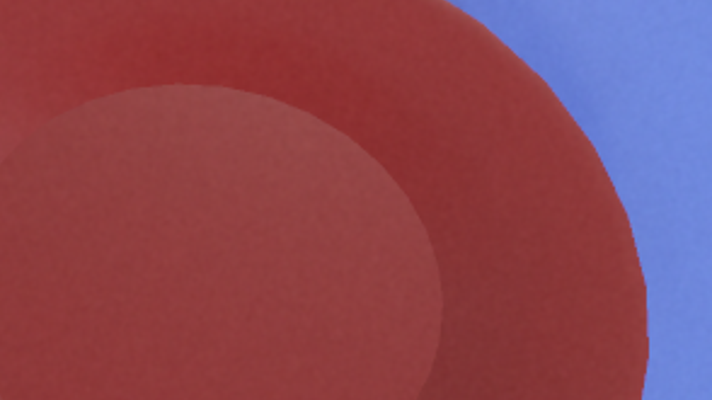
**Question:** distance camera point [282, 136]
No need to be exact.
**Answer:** 24 cm

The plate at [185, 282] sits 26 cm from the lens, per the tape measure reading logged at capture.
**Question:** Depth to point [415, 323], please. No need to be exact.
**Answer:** 26 cm

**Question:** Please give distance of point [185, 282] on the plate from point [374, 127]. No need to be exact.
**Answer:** 5 cm

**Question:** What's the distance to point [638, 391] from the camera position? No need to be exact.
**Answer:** 25 cm

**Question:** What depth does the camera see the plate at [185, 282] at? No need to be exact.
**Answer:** 26 cm

